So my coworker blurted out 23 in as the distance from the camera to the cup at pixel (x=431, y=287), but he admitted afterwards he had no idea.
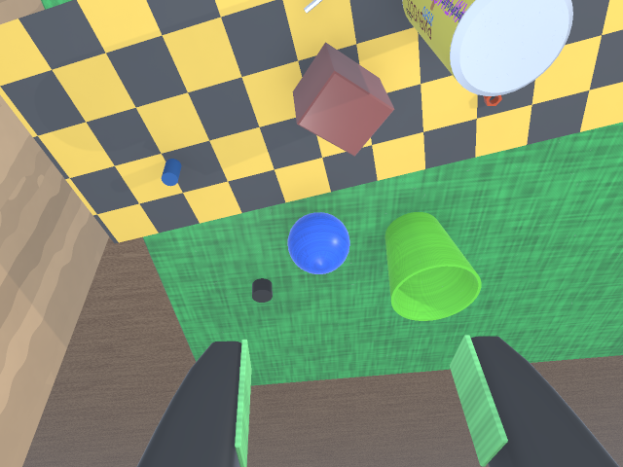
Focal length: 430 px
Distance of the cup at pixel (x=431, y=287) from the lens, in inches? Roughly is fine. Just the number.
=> 19
